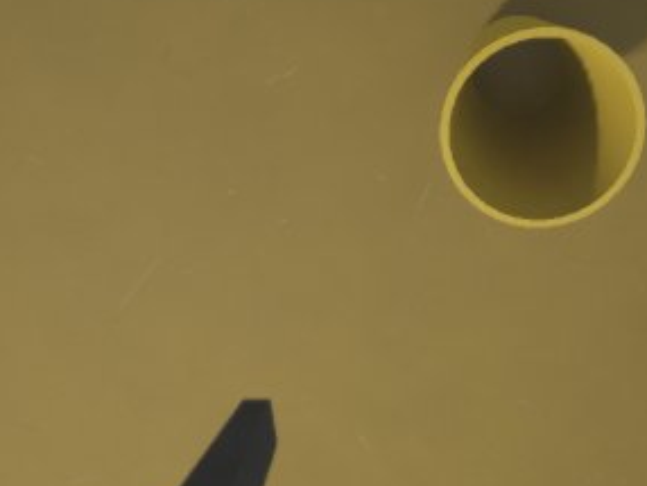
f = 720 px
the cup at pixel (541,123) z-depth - 333 millimeters
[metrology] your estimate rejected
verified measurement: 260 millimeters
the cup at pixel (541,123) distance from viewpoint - 260 millimeters
